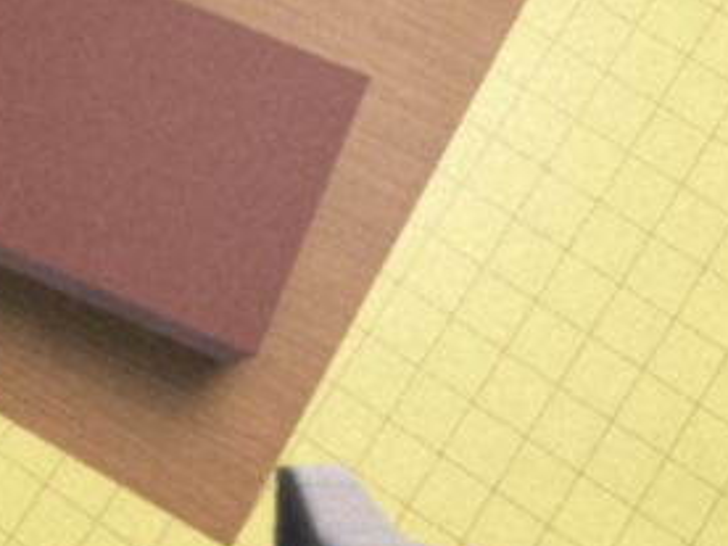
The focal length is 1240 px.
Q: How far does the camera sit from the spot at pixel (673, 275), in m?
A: approx. 0.285 meters
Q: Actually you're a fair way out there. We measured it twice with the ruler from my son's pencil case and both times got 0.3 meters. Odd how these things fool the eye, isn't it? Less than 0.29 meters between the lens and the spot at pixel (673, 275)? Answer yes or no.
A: no
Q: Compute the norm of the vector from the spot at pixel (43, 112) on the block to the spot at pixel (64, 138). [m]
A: approx. 0.007 meters
